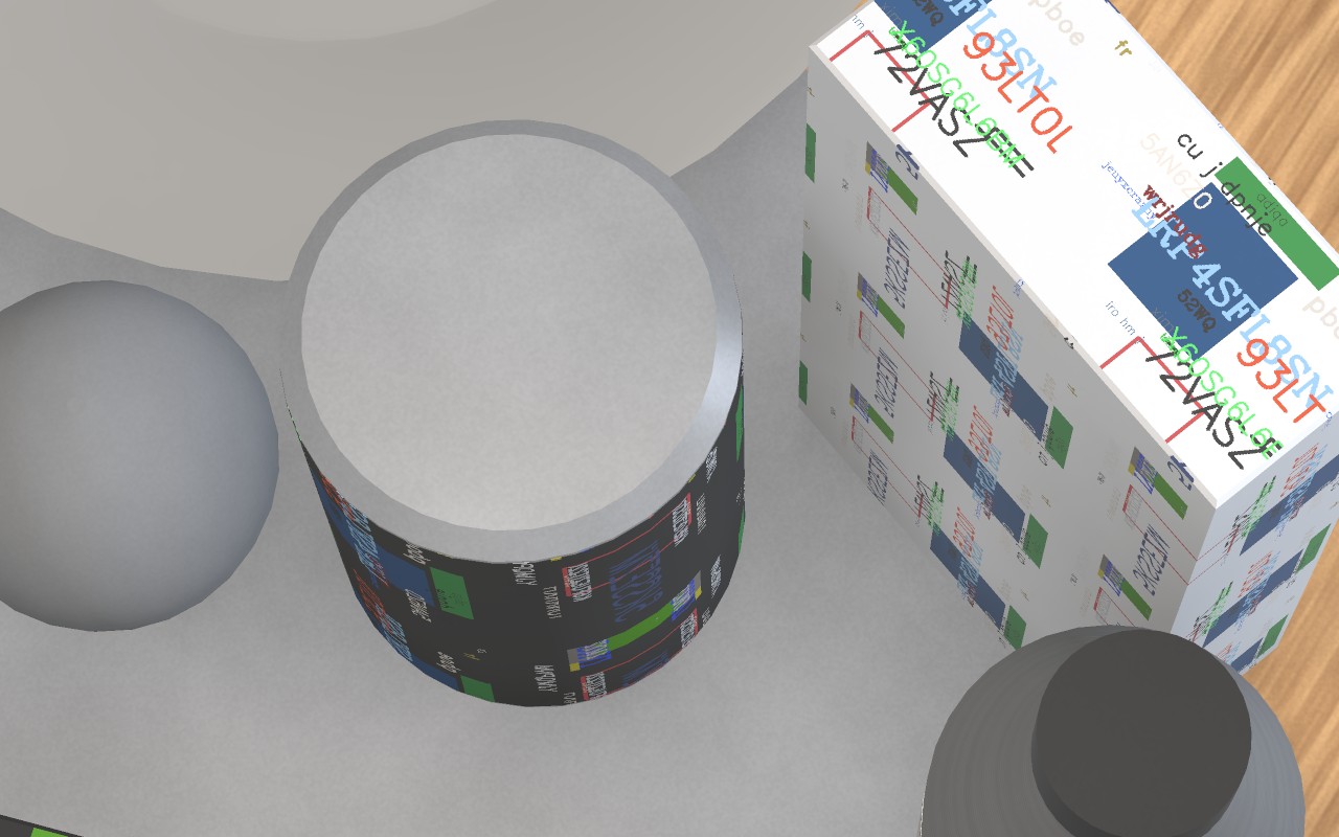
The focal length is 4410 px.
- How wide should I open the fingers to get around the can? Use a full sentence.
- Measured across, the can comes to 72 millimetres.
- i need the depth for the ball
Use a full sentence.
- The ball has a depth from the camera of 746 millimetres.
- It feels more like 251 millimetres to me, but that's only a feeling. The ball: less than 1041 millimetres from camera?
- Yes.
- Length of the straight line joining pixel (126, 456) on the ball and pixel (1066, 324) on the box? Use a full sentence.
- In the real scene, pixel (126, 456) on the ball and pixel (1066, 324) on the box are separated by 194 millimetres, point to point.
